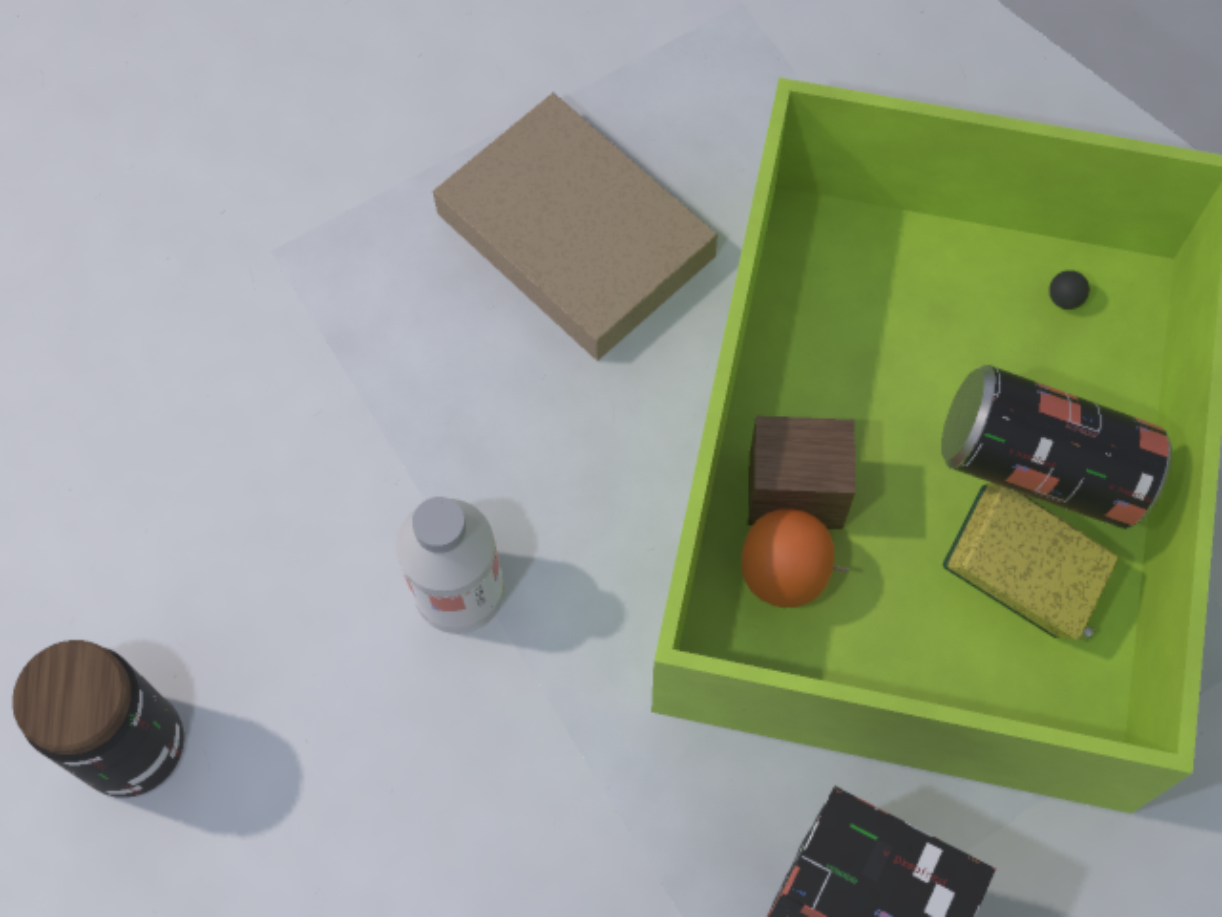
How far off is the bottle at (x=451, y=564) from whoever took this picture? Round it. 0.97 meters or so.
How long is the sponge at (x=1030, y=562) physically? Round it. Roughly 0.1 meters at its longest.
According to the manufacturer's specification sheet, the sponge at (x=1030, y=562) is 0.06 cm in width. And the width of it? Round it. I think there's been a mix-up: it looks like 0.06 meters, not 0.06 cm.
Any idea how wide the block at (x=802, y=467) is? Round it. 0.07 meters, roughly.
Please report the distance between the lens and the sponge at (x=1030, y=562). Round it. It's about 1.02 meters away.
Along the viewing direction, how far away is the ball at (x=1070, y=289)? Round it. It's 1.12 meters away.
